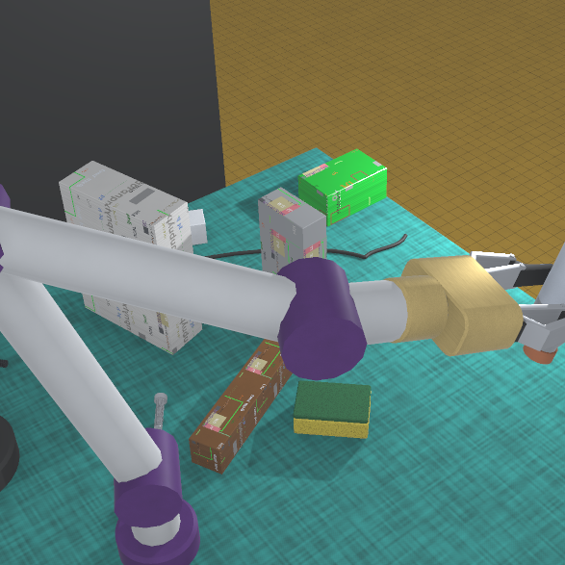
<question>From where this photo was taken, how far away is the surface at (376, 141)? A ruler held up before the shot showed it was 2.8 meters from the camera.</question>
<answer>2.8 meters</answer>
